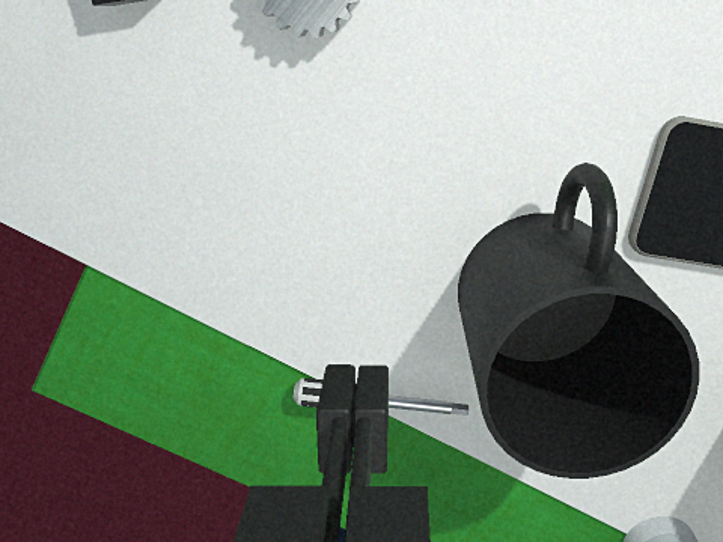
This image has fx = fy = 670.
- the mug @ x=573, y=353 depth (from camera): 0.368 m.
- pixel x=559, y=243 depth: 0.299 m.
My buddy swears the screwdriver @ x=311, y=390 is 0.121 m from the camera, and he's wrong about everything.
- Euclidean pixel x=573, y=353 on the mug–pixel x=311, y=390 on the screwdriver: 0.147 m.
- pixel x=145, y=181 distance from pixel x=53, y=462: 0.984 m.
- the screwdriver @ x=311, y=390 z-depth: 0.373 m.
